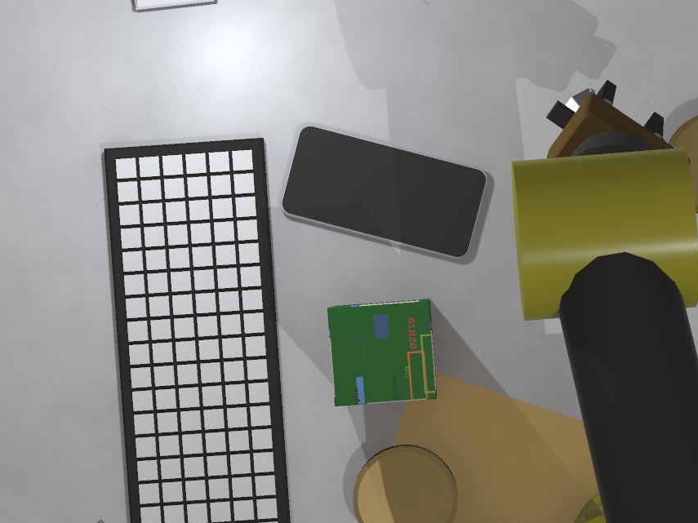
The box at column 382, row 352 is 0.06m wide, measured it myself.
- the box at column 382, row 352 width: 0.06m
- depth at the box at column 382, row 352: 1.69m
